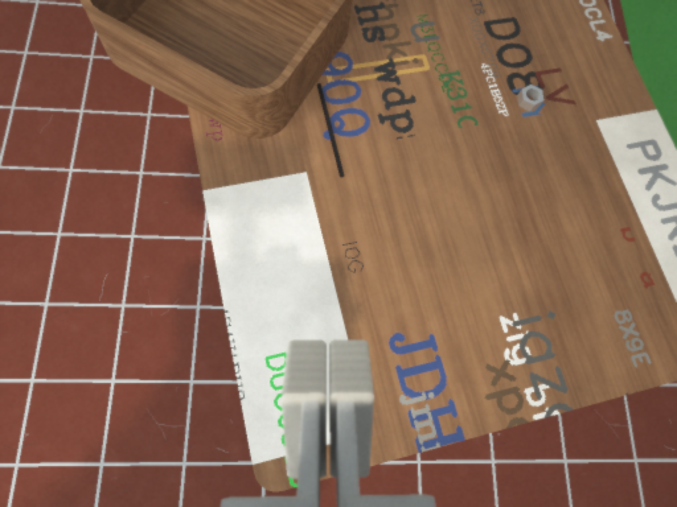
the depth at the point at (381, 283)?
32.8 cm
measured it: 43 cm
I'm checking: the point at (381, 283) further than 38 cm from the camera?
Yes
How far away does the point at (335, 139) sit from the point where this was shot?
46.6 cm
